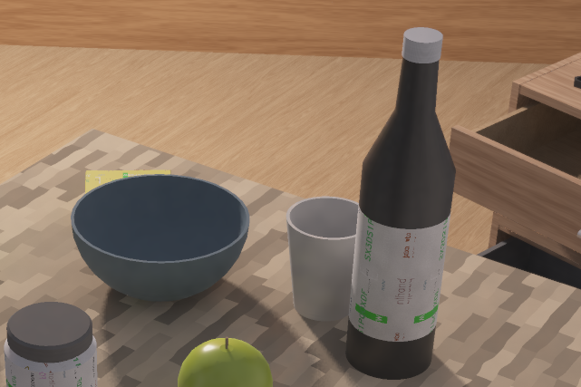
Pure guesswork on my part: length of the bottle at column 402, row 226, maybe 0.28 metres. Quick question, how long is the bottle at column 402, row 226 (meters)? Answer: Maybe 0.31 metres.
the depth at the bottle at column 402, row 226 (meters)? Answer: The camera is 1.29 metres from the bottle at column 402, row 226.
